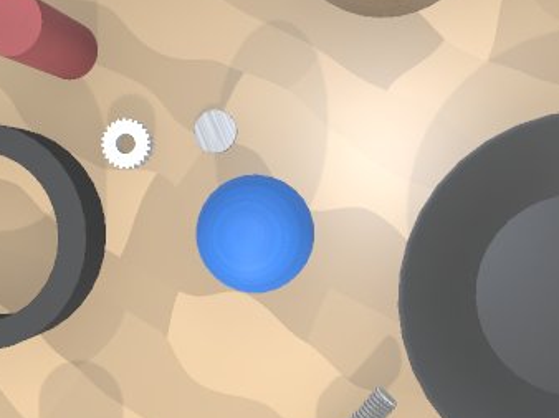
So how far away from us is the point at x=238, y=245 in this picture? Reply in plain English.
Seen from the camera, the point at x=238, y=245 lies at a depth of 28 cm.

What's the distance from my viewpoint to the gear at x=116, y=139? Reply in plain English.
The z-distance from the camera to the gear at x=116, y=139 is 33 cm.

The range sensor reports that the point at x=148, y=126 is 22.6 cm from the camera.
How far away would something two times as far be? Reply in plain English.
It works out to 45.2 cm.

